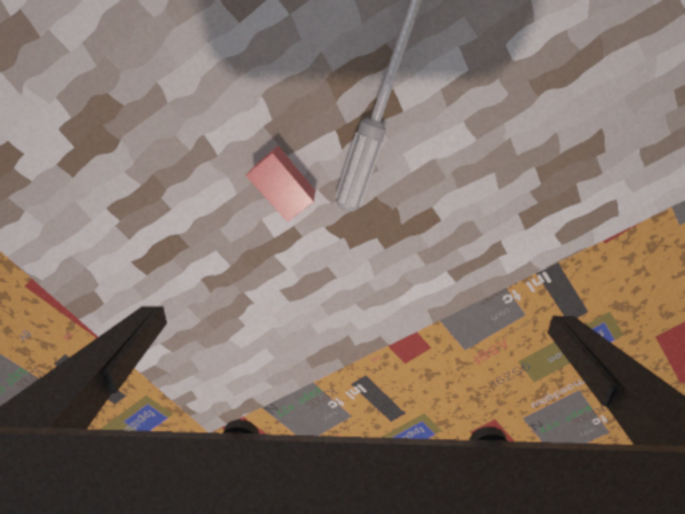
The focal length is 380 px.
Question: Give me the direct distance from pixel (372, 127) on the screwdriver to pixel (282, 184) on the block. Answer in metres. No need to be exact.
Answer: 0.06 m

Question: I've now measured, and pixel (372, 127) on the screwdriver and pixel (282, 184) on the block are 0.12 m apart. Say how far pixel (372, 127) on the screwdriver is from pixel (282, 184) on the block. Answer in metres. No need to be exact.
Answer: 0.12 m

